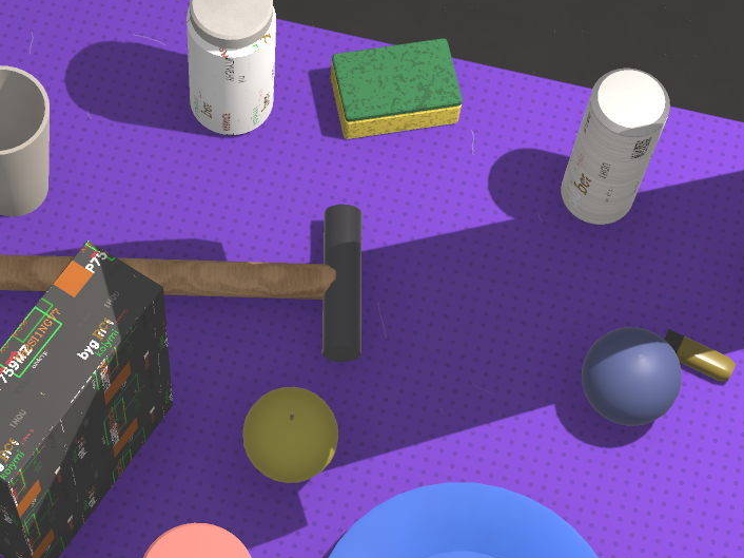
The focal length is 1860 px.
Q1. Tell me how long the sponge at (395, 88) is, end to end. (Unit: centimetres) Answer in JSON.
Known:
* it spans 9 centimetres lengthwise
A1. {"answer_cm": 9}

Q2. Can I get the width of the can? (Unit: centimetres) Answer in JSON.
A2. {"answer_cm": 5}

